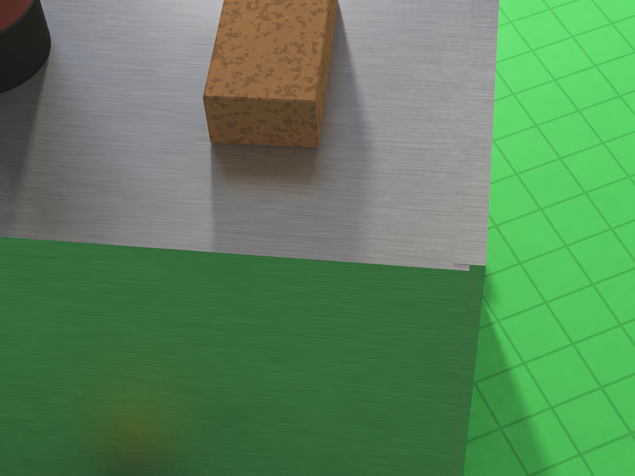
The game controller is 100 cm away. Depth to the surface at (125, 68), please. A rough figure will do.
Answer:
It's 70 cm away.
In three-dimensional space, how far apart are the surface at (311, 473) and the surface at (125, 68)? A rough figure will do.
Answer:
Looks like 29 cm.
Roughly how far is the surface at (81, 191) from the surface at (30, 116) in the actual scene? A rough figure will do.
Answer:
About 7 cm, straight-line.
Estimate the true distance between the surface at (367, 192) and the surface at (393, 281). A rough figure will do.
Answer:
5 cm or so.
